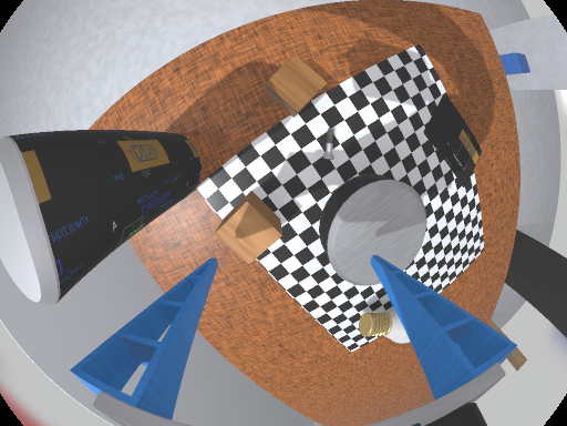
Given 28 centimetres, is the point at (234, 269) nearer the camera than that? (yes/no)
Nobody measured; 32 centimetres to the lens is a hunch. yes
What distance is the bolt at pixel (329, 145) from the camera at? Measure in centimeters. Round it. 14 centimetres
